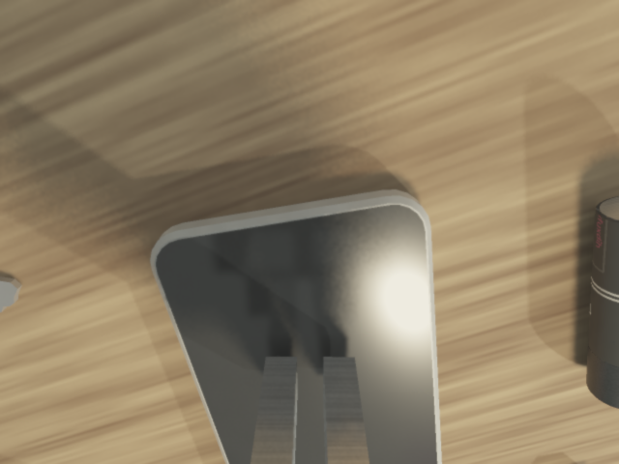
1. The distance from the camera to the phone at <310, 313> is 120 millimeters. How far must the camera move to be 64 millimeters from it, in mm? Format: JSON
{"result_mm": 56}
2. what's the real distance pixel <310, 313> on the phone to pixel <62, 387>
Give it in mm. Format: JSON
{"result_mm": 93}
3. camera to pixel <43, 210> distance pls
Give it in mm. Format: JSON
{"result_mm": 114}
